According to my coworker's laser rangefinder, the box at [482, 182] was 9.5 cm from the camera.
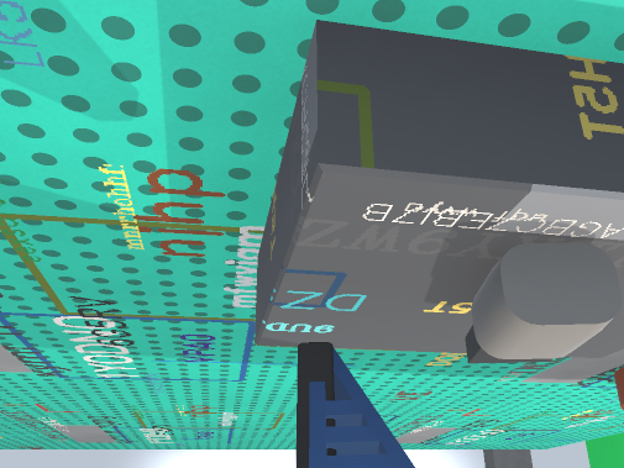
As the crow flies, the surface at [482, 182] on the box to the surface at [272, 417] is 44.3 cm.
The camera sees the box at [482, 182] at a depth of 9.5 cm.
